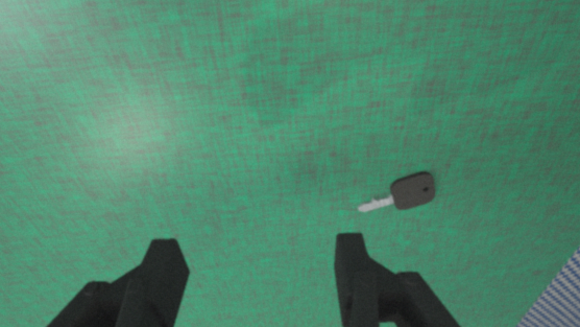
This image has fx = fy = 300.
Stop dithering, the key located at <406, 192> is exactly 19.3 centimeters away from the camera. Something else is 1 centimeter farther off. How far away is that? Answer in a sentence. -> It works out to 20.3 centimeters.
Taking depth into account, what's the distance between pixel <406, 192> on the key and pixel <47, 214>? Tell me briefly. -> 23.4 centimeters
